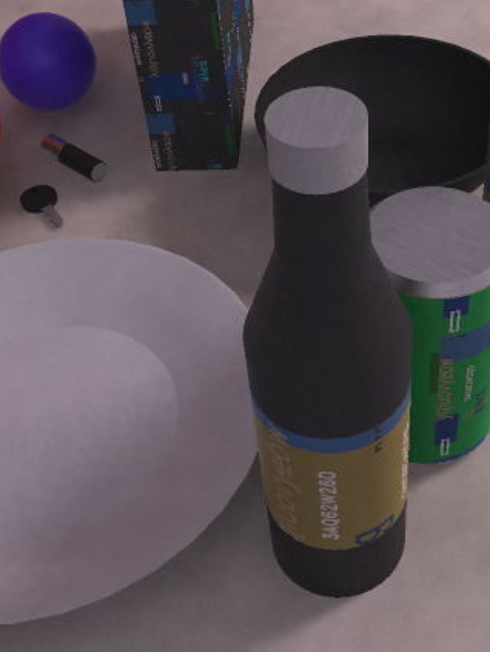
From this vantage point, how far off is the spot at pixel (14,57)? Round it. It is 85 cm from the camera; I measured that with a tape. 85 cm
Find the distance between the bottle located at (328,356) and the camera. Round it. approx. 42 cm
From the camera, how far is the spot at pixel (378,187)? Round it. approx. 79 cm
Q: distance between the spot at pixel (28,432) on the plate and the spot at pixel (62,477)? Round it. approx. 4 cm
